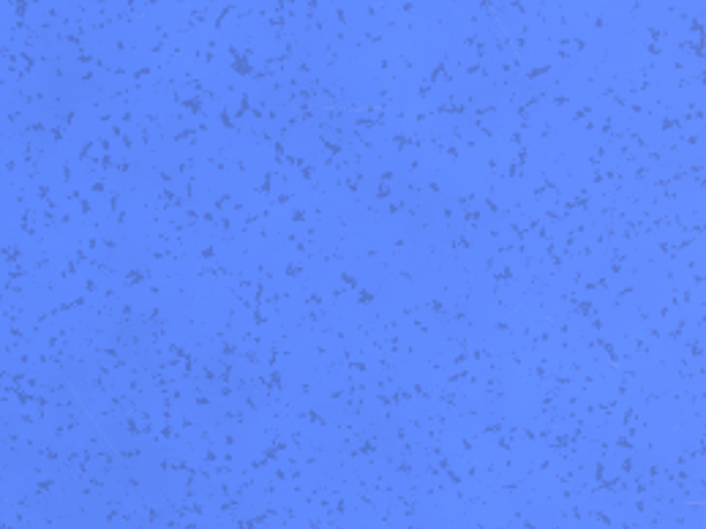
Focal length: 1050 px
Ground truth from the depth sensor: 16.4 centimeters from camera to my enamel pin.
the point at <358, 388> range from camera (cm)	33.5
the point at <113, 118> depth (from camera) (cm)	32.5
